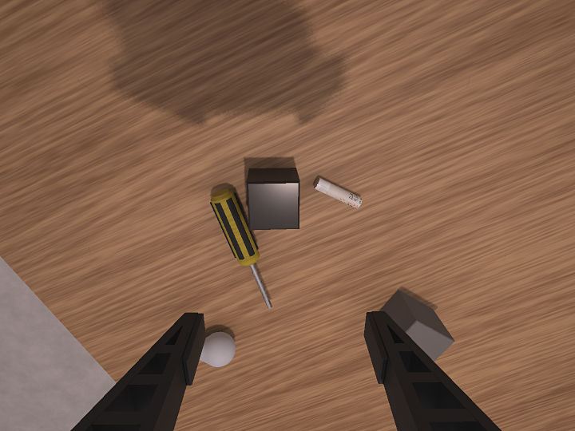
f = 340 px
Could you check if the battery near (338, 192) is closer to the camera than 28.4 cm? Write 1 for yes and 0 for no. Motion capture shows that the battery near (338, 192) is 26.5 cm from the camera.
1
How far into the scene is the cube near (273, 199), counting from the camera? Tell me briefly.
The depth is 23.5 cm.
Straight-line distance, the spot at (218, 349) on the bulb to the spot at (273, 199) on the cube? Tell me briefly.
I get 15.3 cm.
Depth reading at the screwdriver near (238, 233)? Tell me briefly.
Depth: 26.3 cm.
